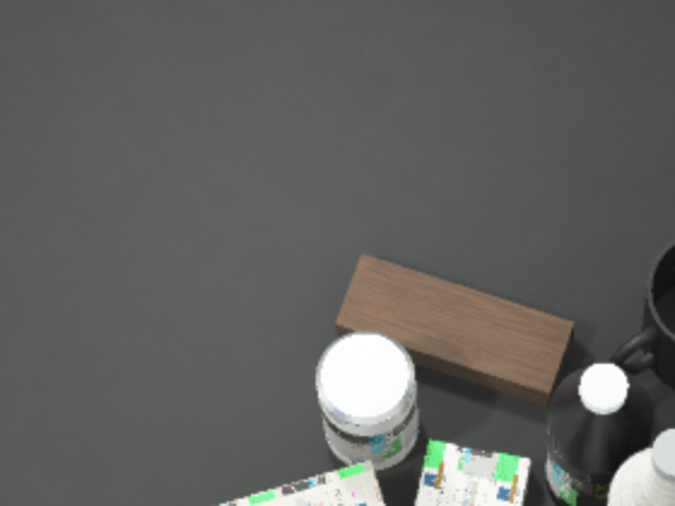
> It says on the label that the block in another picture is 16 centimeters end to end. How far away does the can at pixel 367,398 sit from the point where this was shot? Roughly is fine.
About 219 centimeters from the camera.
